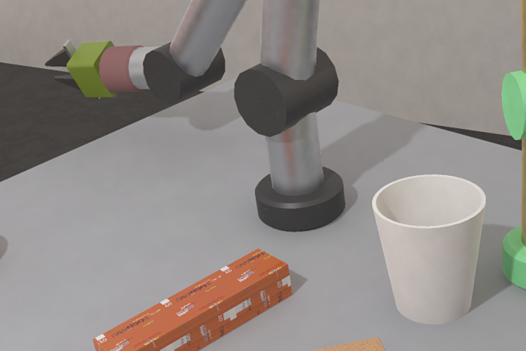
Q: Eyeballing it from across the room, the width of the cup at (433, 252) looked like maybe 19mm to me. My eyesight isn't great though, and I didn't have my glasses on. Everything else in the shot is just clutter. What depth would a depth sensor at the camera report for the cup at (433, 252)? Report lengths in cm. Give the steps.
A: Actual size ≈ 7.7 cm
Endpoints: (381, 241), (477, 255)
Size in the image = √((477 - 381)² + (255 - 241)²) = 97 px
Focal length ≈ 850 px
Depth = focal length · actual size / size in the image = 850 · 7.7 / 97 = 67.5 cm
